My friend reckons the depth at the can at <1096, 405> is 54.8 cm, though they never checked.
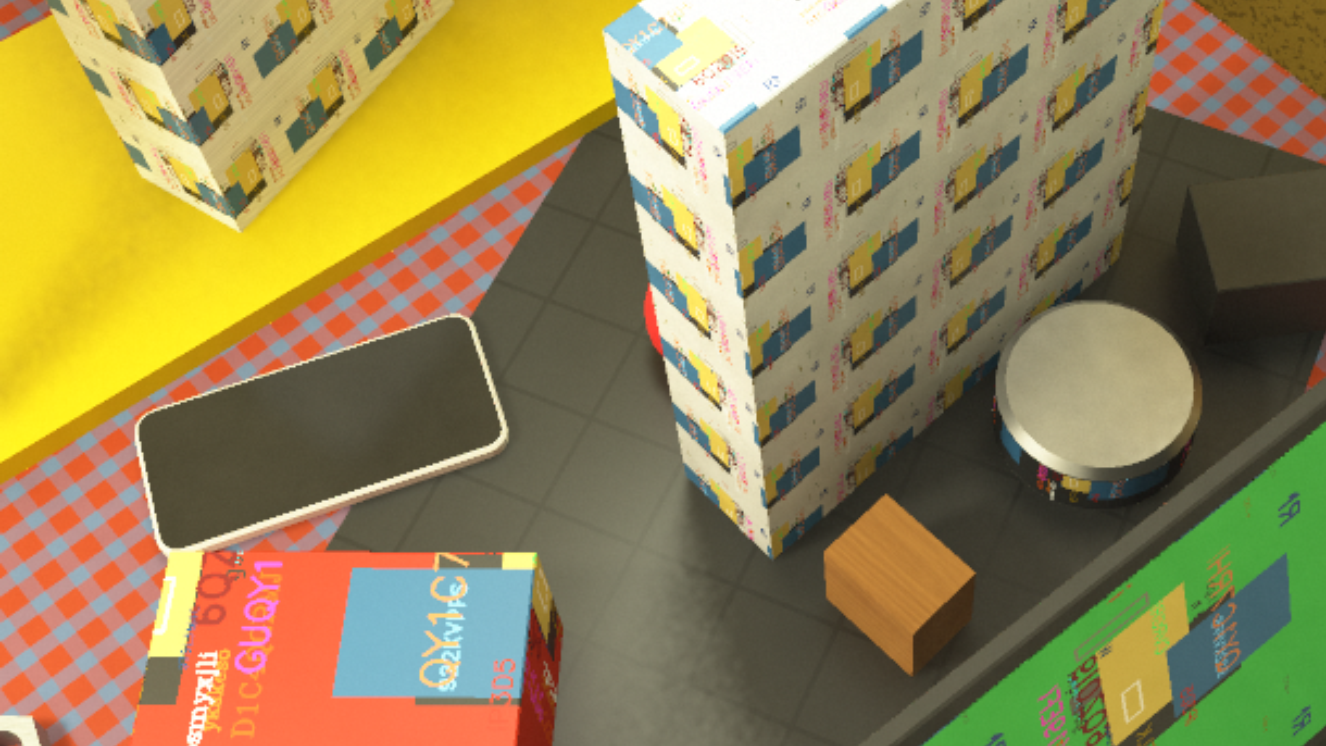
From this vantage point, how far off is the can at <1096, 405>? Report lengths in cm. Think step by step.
Actual size ≈ 8.4 cm
Opposite edges: (994, 405), (1201, 405)
Size in the image = 1201 − 994 = 207 px
Focal length ≈ 2010 px
Distance = focal length × actual size ÷ size in the image = 2010 × 8.4 ÷ 207 = 81.6 cm
